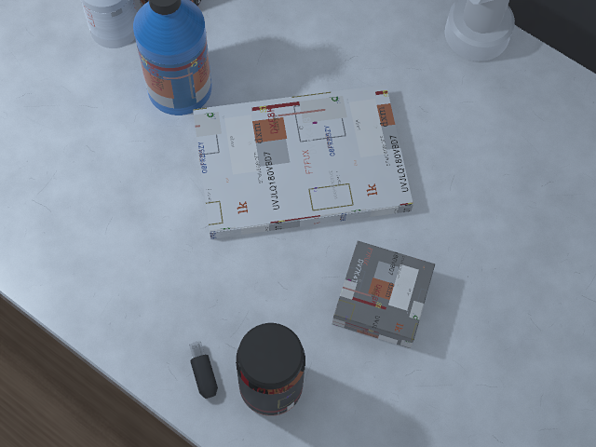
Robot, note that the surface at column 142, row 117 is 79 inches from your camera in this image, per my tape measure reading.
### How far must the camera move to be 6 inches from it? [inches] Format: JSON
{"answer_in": 73}

